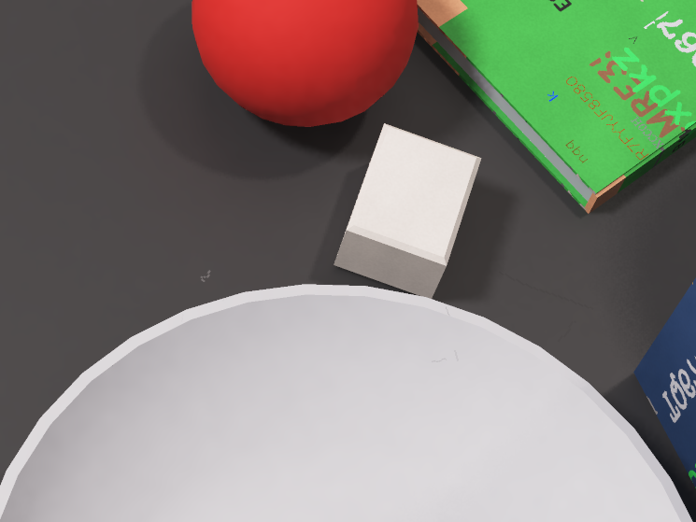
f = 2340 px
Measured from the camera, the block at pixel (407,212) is 0.63 meters away.
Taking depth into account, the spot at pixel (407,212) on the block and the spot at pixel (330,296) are 0.041 meters apart.
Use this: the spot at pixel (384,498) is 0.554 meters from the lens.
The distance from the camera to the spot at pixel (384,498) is 0.554 meters.
